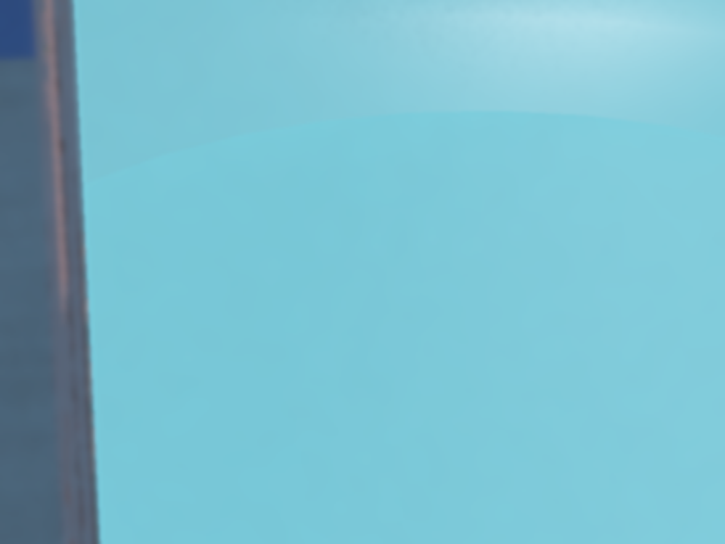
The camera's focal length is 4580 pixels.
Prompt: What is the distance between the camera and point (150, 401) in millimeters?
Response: 522 mm

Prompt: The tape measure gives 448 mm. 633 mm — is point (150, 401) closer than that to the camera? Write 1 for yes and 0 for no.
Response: 1

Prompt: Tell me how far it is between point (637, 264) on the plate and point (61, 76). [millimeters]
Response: 228 mm

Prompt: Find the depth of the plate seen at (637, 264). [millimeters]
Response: 473 mm

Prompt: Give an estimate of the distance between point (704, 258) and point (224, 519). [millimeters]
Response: 72 mm

